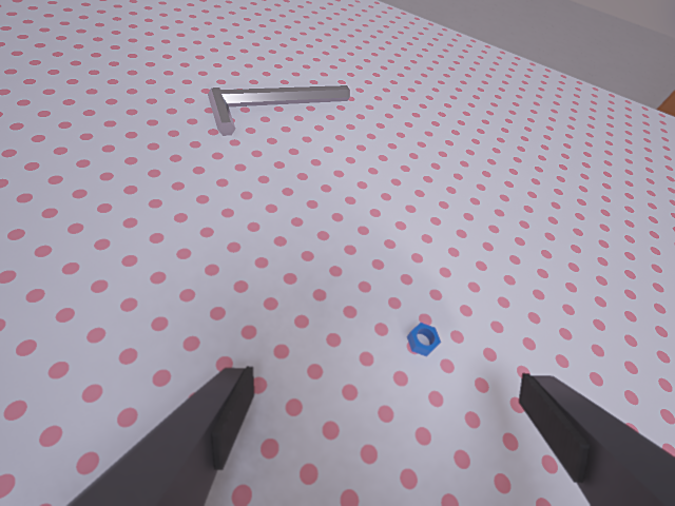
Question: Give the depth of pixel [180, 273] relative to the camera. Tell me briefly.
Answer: 133 mm, roughly.

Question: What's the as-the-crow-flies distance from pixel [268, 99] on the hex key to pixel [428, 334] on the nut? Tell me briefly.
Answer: ~148 mm

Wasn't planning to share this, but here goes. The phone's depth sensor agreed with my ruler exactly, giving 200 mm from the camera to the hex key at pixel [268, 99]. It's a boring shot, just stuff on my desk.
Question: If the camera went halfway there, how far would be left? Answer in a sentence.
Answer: That would be 100 mm.

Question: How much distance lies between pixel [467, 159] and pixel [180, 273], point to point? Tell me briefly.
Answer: 158 mm

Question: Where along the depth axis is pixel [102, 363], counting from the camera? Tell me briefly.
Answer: 111 mm.

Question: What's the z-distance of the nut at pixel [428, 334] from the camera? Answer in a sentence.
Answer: The camera is 133 mm from the nut at pixel [428, 334].

